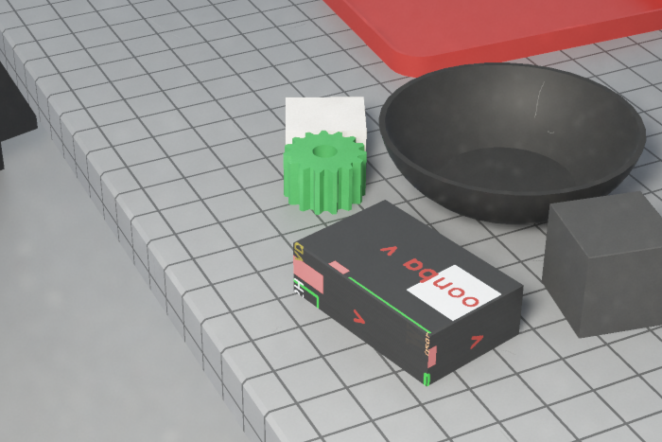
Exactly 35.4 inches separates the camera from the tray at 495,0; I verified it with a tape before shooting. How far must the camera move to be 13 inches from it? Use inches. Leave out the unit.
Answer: 22.4
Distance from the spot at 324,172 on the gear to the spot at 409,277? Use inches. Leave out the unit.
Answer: 3.9
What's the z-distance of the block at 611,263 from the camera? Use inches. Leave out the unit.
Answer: 23.9
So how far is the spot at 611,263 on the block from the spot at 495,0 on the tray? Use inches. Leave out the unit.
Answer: 12.9
